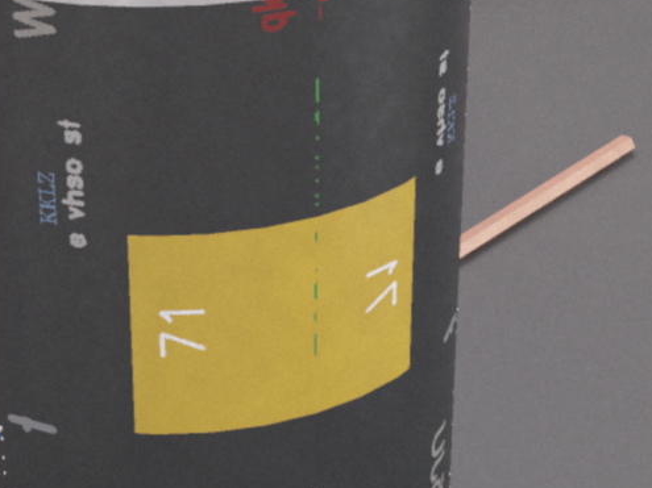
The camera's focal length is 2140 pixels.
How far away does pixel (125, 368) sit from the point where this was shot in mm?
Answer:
approx. 218 mm
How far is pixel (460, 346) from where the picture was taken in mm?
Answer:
approx. 372 mm
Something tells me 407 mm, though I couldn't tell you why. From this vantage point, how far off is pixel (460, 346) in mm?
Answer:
approx. 372 mm
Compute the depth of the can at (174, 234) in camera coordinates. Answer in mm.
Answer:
approx. 211 mm
